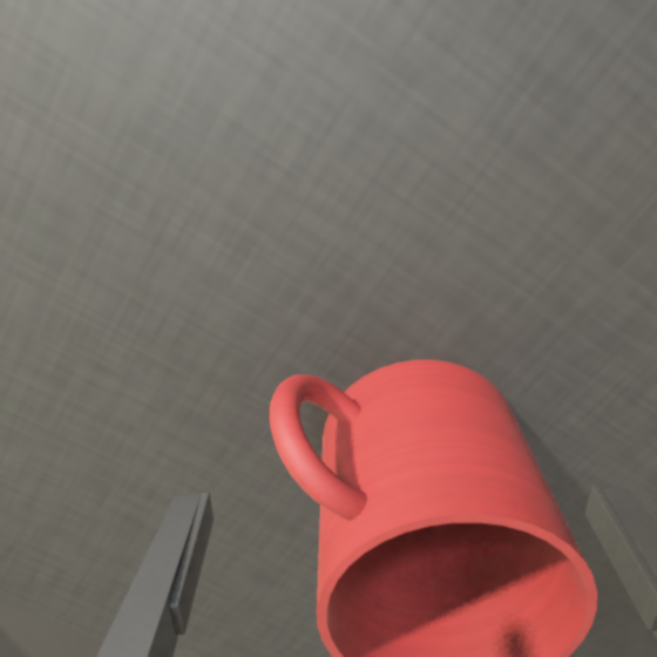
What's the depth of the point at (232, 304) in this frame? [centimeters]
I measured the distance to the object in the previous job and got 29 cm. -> 21.8
